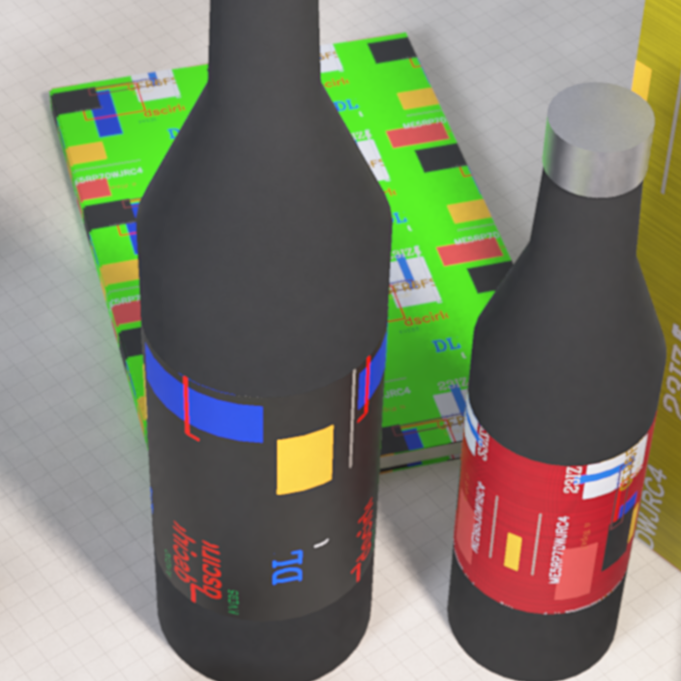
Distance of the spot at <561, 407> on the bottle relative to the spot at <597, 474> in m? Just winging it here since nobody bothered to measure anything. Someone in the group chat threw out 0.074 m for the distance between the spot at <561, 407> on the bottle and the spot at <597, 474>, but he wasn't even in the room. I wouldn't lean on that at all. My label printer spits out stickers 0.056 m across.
About 0.034 m, straight-line.
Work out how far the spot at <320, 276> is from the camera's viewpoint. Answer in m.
That's 0.651 m.
